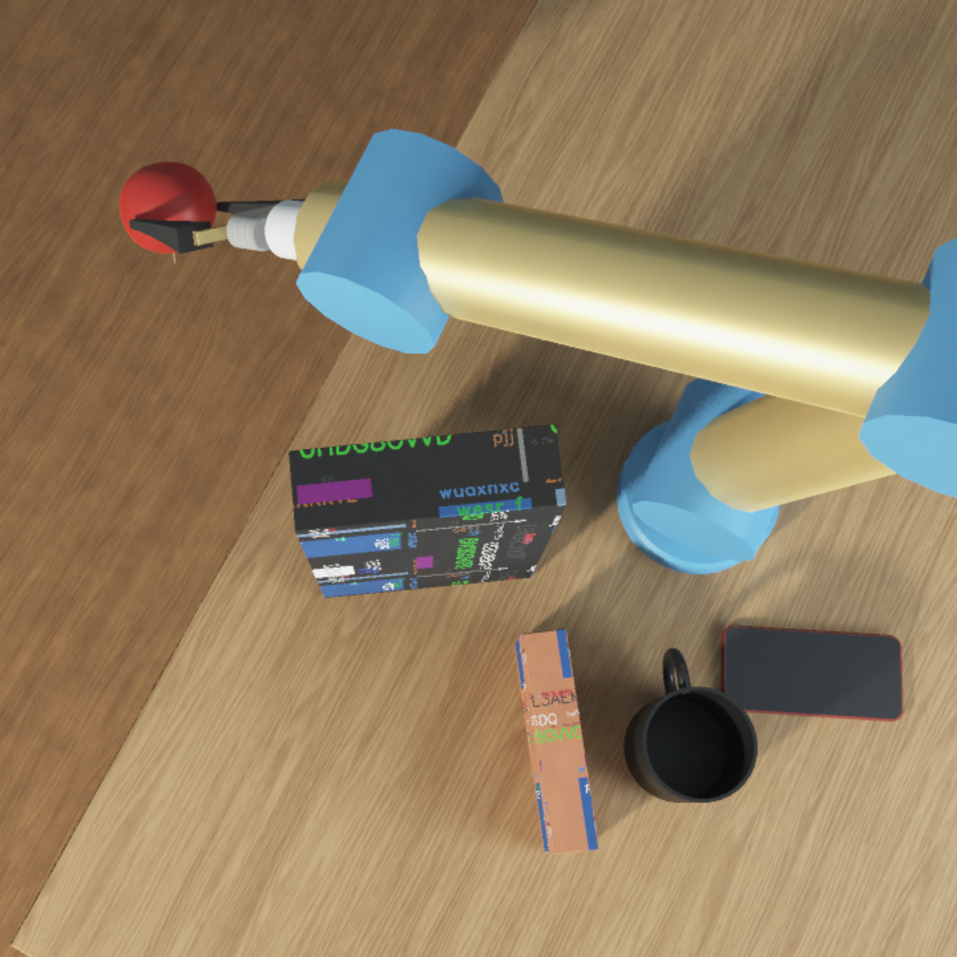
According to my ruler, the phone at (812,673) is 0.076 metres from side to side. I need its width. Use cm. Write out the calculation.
Physical size ≈ 7.6 cm (from the question)
Answer: 7.6 cm
